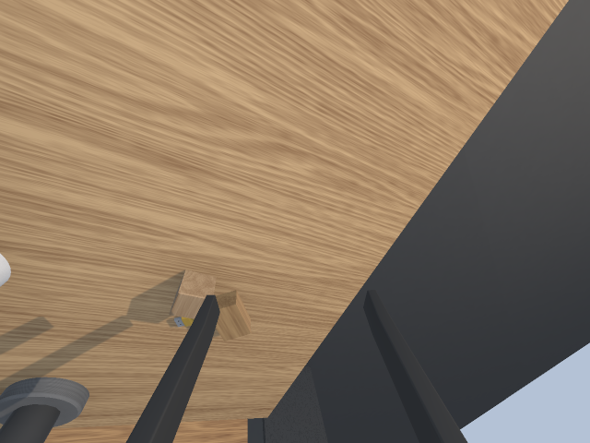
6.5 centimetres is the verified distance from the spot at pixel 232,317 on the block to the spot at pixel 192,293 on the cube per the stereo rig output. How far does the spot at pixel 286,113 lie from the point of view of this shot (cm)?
Around 18.5 centimetres
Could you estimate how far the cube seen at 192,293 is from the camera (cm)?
Around 22 centimetres
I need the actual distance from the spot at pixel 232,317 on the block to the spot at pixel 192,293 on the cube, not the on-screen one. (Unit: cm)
6.5 centimetres
